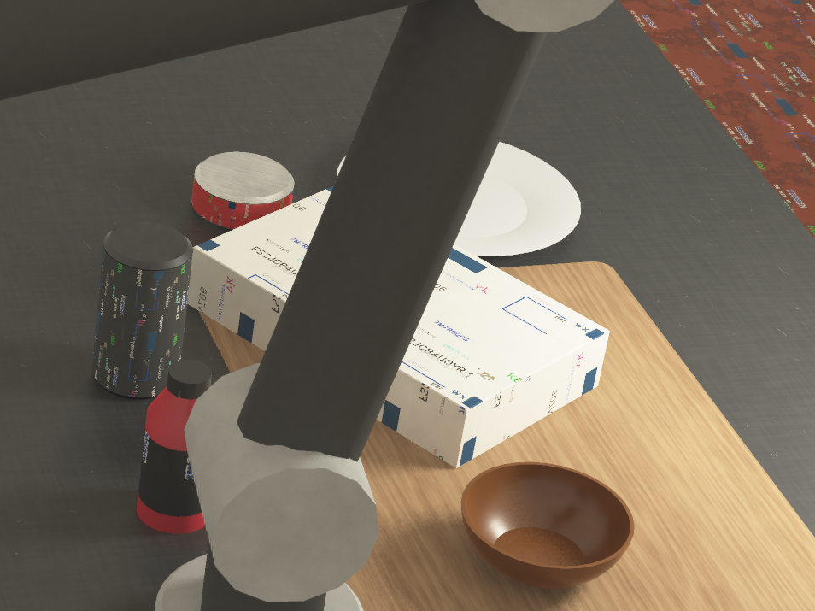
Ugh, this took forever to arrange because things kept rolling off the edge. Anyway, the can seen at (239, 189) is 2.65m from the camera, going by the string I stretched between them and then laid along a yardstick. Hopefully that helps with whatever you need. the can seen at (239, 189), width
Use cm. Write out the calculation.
Depth = 265.0 cm (from the question)
Endpoints: (192, 206), (282, 166)
Size in the image = √((282 − 192)² + (206 − 166)²) = 98 px
Focal length ≈ 2600 px
Physical size = depth × size in the image ÷ focal length = 265.0 × 98 ÷ 2600 = 10.0 cm
